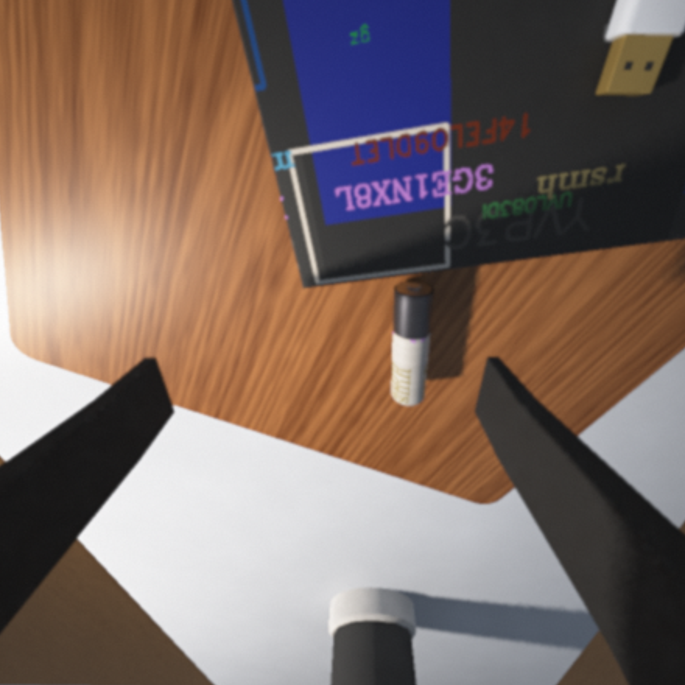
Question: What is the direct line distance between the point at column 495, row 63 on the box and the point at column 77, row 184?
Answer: 6.5 in.

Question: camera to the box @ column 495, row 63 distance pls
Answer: 2.8 in.

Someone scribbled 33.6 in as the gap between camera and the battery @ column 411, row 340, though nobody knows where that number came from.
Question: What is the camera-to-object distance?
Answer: 5.5 in.

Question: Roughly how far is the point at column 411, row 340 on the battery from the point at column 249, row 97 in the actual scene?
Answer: 4.7 in.

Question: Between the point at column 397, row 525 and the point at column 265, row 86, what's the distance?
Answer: 12 in.

